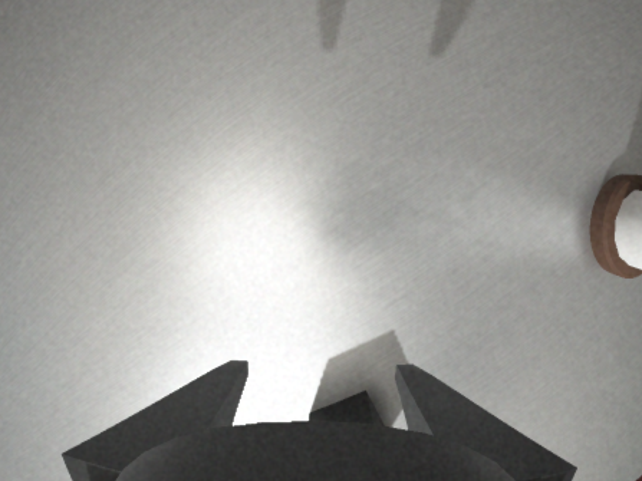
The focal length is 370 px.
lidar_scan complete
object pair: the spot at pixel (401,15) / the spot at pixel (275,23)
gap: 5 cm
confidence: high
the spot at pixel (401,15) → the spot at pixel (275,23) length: 5 cm
